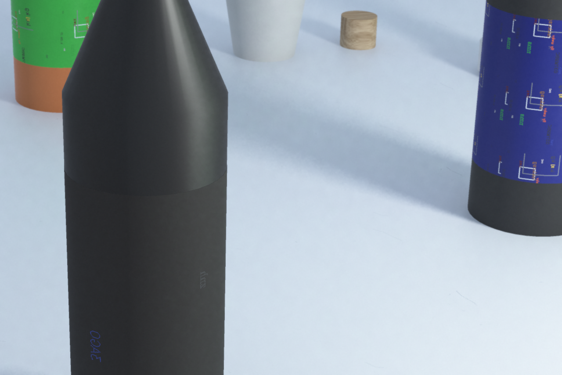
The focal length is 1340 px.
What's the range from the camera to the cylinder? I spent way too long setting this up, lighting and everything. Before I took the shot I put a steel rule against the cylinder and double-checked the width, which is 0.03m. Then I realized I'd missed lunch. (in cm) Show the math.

Real span = 3.0 cm (your figure)
Edges: (340, 29), (376, 31)
Span in the image = sqrt((376 - 340)^2 + (31 - 29)^2) = 36 px
Depth = focal length * real span / span in the image = 1340 * 3.0 / 36 = 111.7 cm
